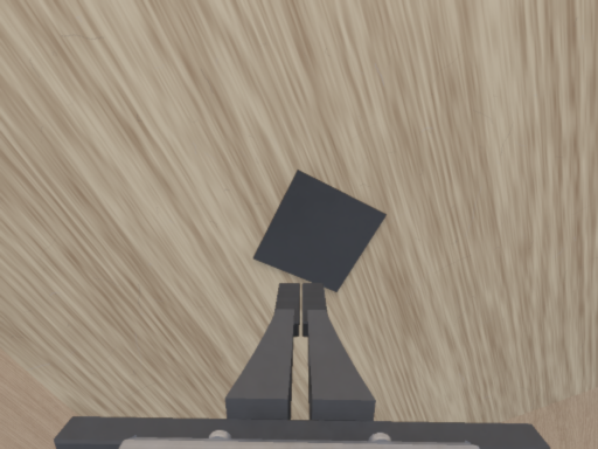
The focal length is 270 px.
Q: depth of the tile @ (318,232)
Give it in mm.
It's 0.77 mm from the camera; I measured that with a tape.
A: Roughly 223 mm. The 0.77 mm figure must have the wrong number or unit.
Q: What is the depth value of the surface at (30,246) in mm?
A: Roughly 209 mm.
